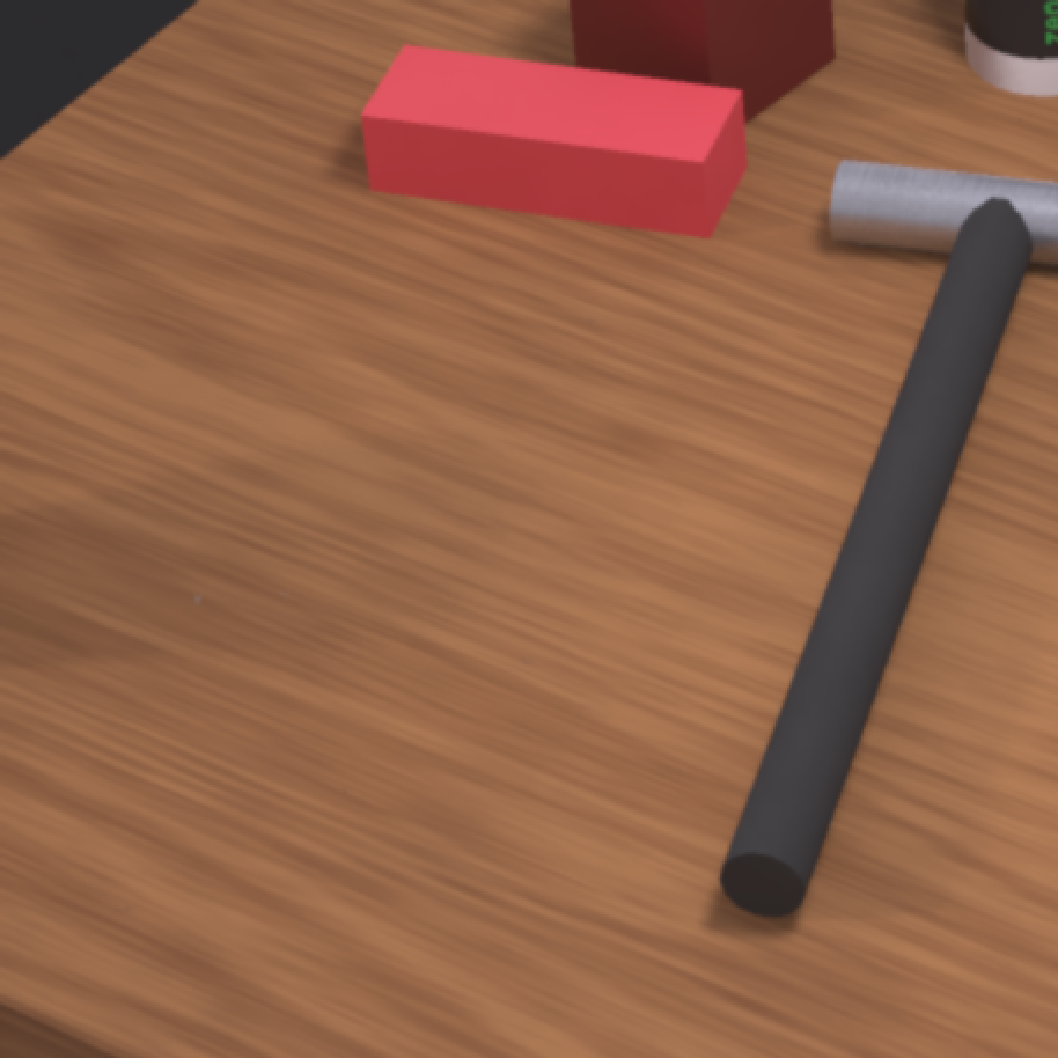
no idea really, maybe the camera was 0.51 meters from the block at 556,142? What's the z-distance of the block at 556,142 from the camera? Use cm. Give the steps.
Real span ≈ 12.7 cm
Edge pixels: (364, 113), (747, 167)
Span in the image = √((747 - 364)² + (167 - 113)²) = 387 px
Focal length ≈ 5050 px
Distance = focal length × real span / span in the image = 5050 × 12.7 / 387 = 165.7 cm
